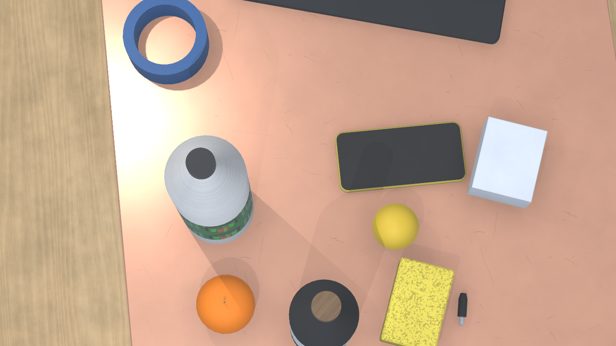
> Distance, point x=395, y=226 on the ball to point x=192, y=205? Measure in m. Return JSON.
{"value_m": 0.3}
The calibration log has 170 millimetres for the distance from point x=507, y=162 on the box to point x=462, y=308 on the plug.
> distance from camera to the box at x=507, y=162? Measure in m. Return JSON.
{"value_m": 1.52}
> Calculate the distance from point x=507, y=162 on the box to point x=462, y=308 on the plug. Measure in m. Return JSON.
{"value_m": 0.17}
